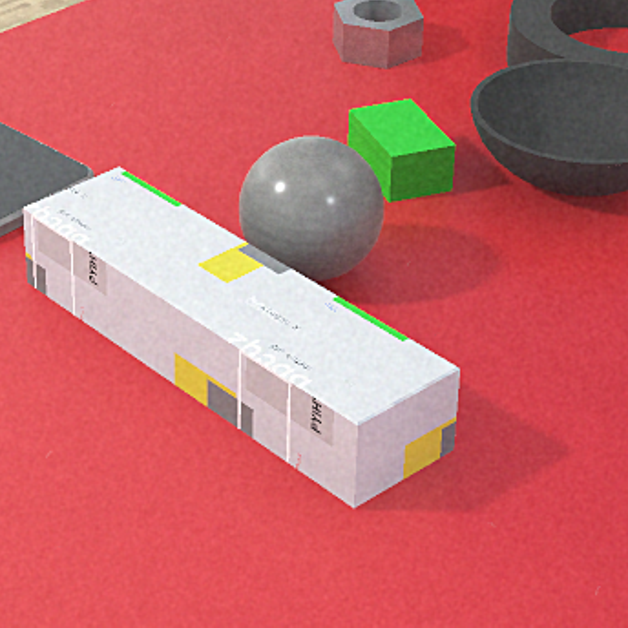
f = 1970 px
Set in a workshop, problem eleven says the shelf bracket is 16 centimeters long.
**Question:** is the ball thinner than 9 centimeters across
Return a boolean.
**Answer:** true

